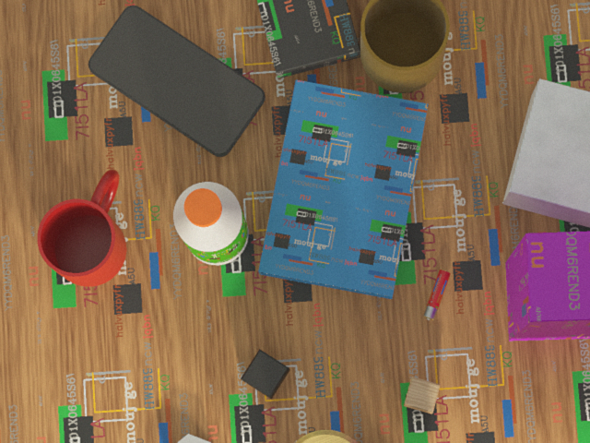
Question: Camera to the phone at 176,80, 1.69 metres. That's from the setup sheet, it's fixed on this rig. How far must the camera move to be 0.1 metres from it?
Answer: 1.59 metres.

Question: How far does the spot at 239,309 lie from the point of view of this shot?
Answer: 1.67 metres.

